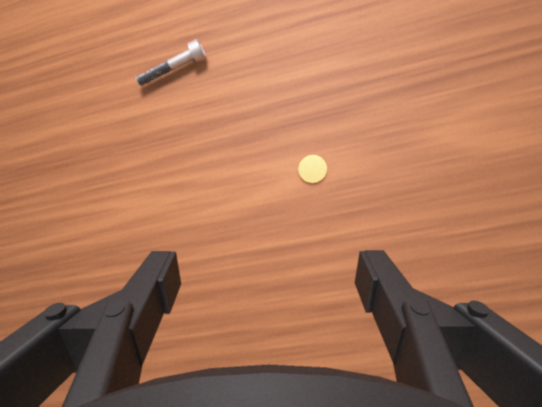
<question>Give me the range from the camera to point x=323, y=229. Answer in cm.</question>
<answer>Around 20.3 centimeters</answer>
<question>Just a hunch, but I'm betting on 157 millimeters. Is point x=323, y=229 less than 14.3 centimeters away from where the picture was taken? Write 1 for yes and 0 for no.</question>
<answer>0</answer>
